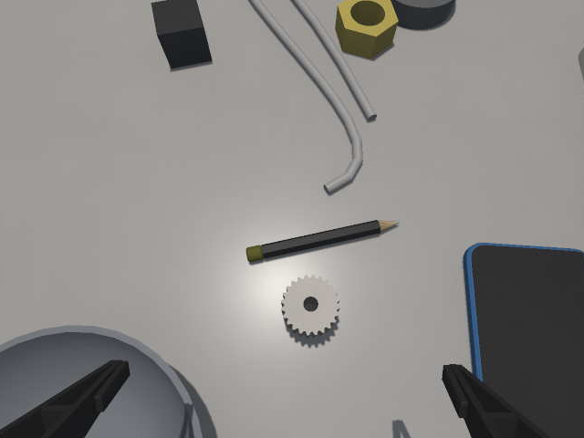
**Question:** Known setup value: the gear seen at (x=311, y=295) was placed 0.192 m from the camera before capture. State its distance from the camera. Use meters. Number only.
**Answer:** 0.192

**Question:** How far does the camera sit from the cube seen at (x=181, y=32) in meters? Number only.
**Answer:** 0.249

